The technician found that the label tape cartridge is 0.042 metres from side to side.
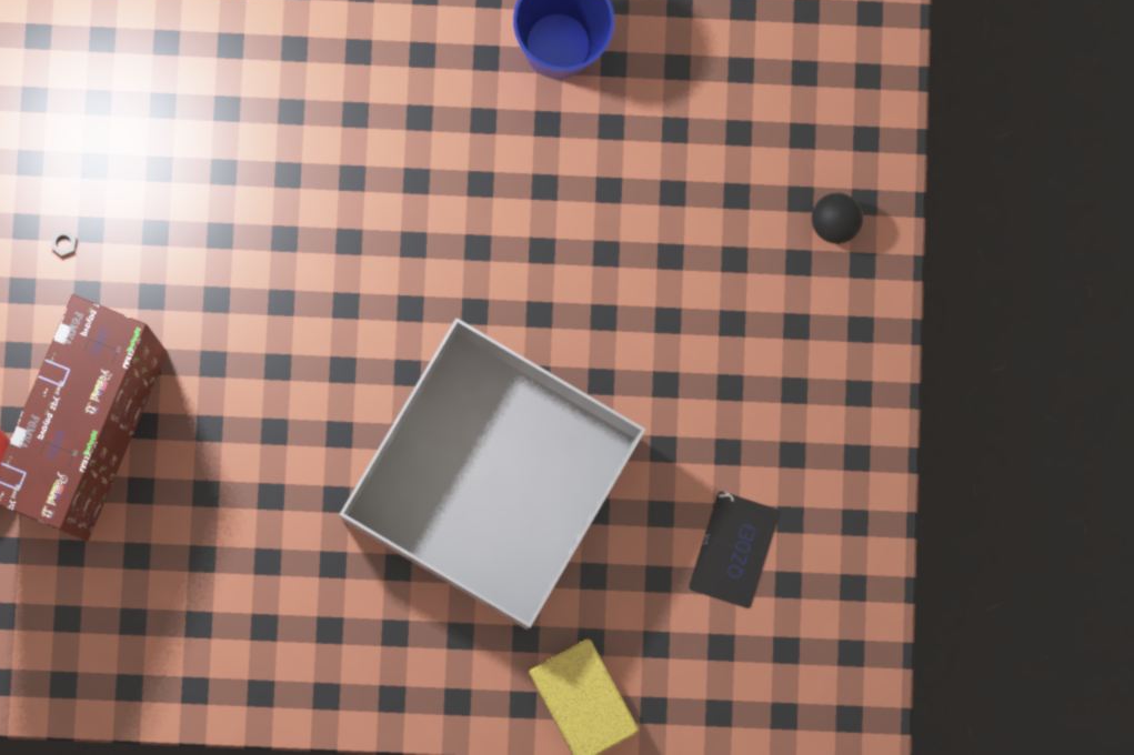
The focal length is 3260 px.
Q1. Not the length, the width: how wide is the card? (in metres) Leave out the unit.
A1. 0.05

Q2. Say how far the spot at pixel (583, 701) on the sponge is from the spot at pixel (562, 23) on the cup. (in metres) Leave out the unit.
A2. 0.57

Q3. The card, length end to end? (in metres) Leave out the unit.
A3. 0.09

